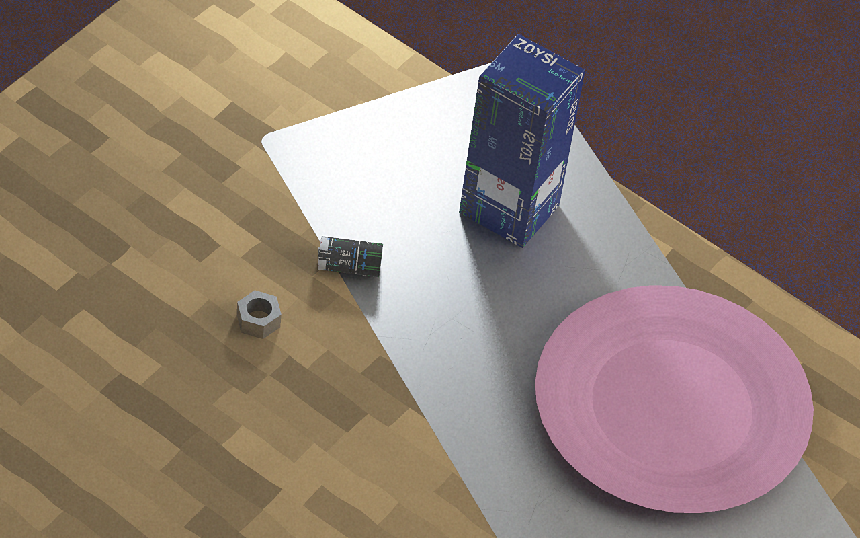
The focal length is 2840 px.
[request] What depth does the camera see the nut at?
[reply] The range from the camera to the nut is 2.74m.
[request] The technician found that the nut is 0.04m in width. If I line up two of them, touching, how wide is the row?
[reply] That comes to 0.08m.
